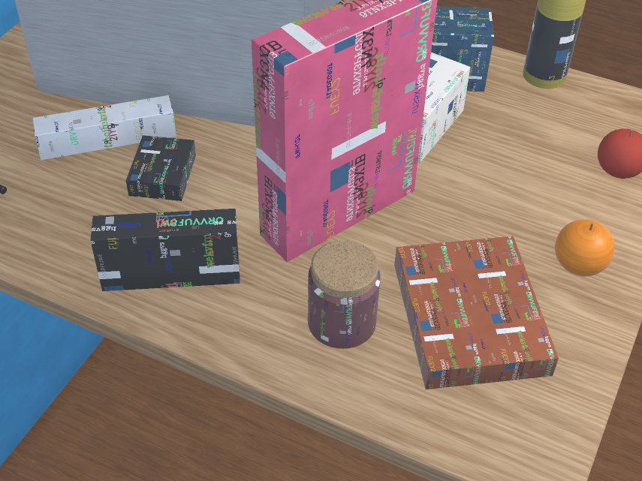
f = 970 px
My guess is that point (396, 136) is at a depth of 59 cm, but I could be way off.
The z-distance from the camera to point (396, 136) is 115 cm.
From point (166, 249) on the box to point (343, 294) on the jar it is 22 cm.
